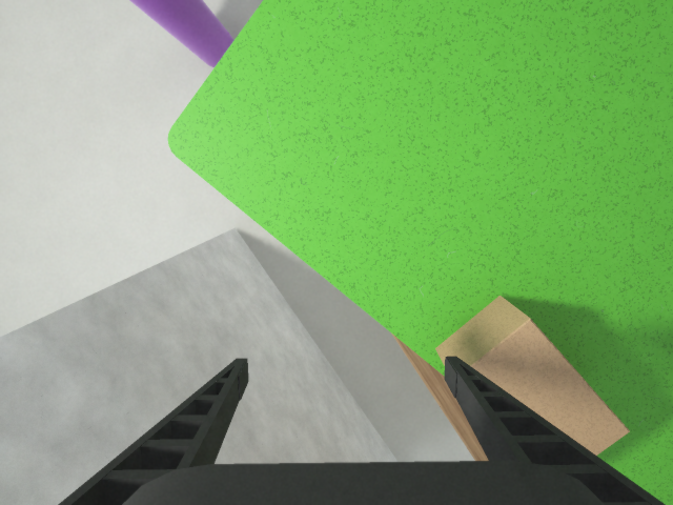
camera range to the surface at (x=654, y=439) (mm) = 290
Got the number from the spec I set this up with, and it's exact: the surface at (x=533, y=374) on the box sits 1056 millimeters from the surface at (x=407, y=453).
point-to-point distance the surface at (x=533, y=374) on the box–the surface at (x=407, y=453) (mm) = 1056
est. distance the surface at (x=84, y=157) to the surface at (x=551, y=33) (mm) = 1095
